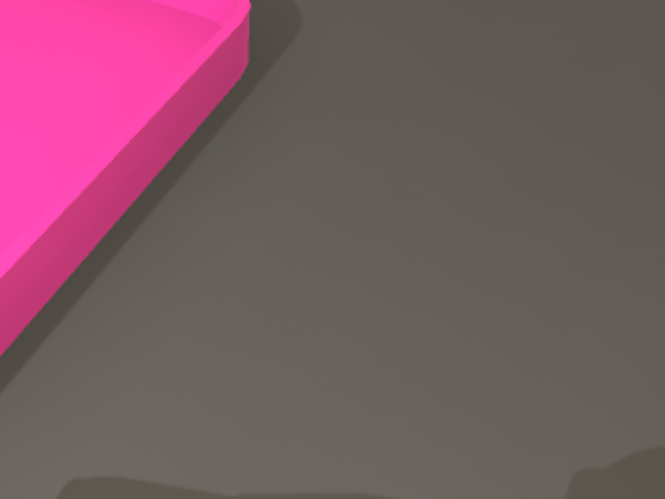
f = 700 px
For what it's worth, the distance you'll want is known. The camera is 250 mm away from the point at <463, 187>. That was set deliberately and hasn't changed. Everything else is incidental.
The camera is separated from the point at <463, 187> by 250 mm.
